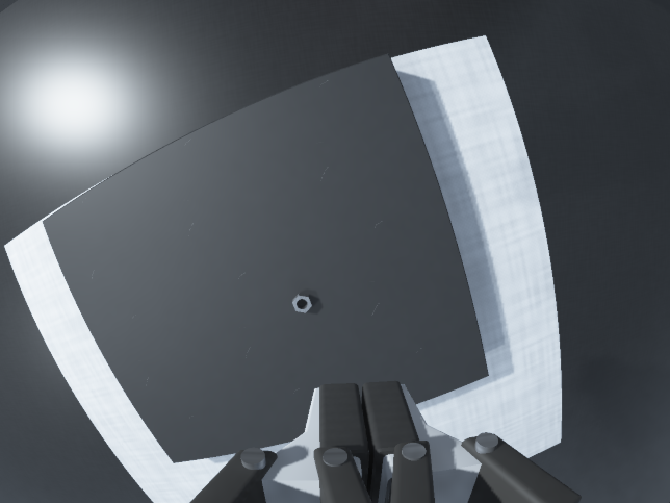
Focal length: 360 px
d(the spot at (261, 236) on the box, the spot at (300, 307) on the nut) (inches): 1.8
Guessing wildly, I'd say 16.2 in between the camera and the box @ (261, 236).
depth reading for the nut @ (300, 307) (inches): 7.9
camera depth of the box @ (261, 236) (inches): 7.7
